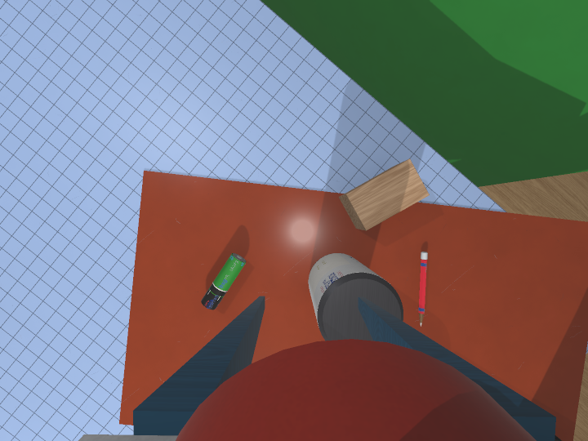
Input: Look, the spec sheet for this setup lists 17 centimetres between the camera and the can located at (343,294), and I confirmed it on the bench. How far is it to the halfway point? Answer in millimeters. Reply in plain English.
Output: That would be 85 mm.
